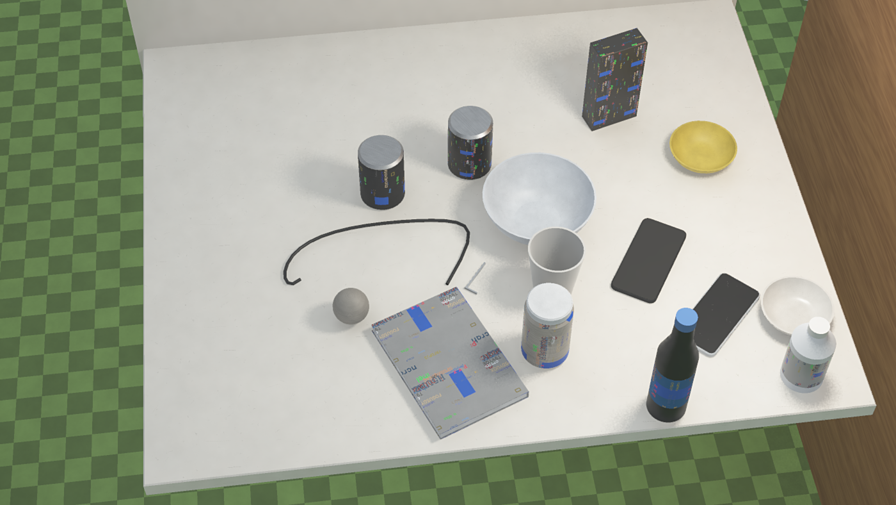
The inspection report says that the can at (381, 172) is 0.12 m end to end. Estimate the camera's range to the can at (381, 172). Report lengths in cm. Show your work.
Real size ≈ 12.0 cm, as given
Edges: (380, 135), (382, 209)
Apparent size = √((382 - 380)² + (209 - 135)²) = 74 px
Focal length ≈ 1460 px
Depth = focal length × real size / apparent size = 1460 × 12.0 / 74 = 236.8 cm
